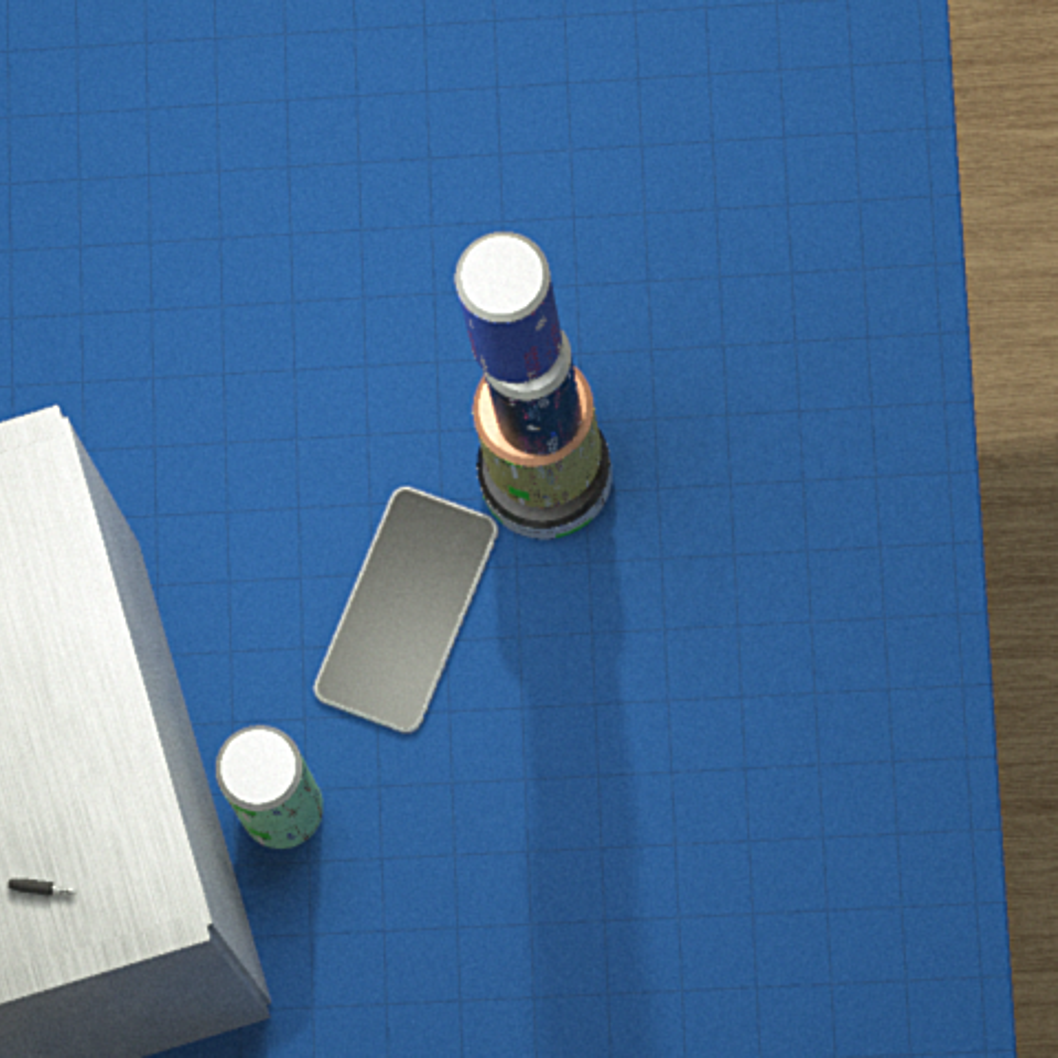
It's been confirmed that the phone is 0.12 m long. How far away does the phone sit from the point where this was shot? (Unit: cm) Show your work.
Physical size = 12.0 cm, as given
Opposite edges: (362, 718), (448, 503)
Size in the image = sqrt((448 - 362)^2 + (718 - 503)^2) = 232 px
Focal length ≈ 4820 px
Distance from the camera = focal length * physical size / size in the image = 4820 * 12.0 / 232 = 249.3 cm
